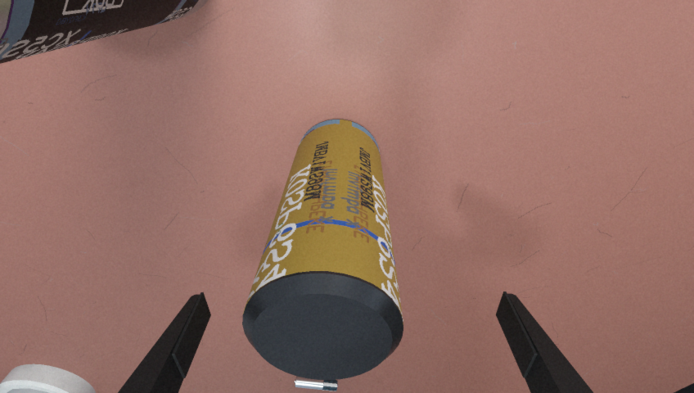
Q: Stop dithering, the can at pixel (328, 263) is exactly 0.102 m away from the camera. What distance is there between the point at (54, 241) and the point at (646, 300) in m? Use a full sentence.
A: The straight-line distance between the point at (54, 241) and the point at (646, 300) is 0.484 m.
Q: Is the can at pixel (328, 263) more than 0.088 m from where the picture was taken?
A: Yes.
